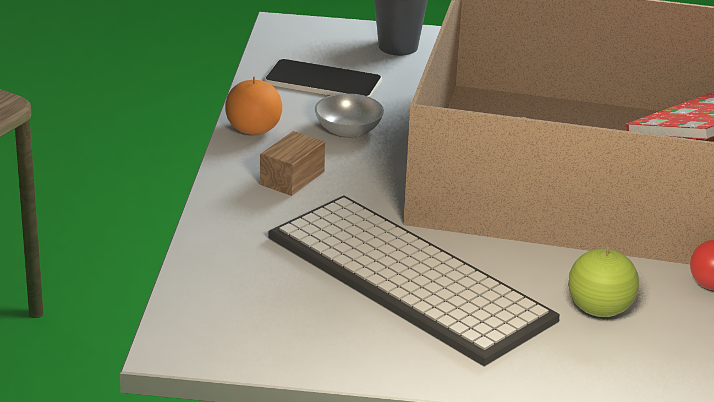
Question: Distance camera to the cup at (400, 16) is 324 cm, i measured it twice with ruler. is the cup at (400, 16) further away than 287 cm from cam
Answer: Yes.

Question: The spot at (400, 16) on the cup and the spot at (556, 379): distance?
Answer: Around 103 cm.

